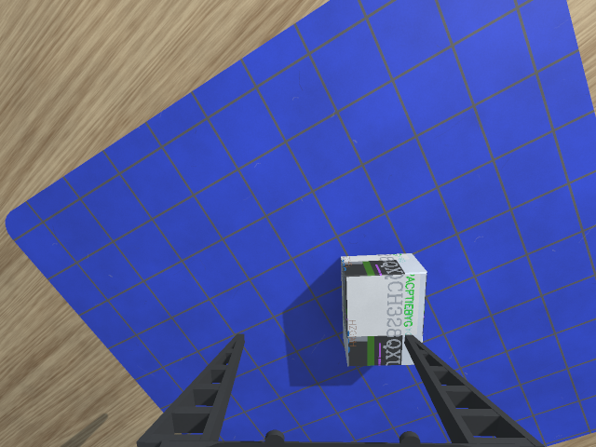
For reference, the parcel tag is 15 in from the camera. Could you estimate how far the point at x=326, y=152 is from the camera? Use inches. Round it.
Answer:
8 in
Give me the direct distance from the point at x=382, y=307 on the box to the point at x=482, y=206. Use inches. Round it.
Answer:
4 in
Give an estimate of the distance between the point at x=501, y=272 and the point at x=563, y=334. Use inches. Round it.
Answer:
3 in
